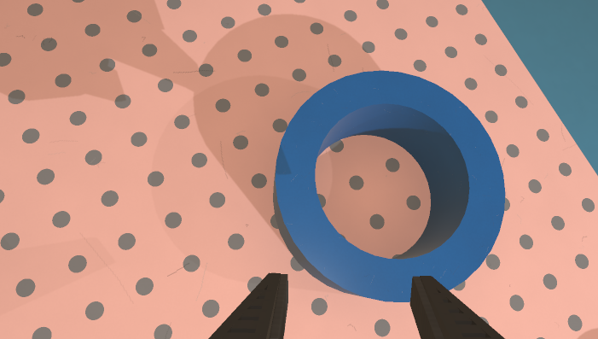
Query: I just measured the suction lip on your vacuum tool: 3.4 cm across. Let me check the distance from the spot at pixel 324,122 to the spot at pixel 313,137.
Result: I get 0.9 cm.
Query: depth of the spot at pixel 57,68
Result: 24.3 cm.
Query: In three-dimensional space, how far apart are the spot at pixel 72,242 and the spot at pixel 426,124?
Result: It's about 19.5 cm.
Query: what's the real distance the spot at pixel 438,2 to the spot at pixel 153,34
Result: I get 19.3 cm.
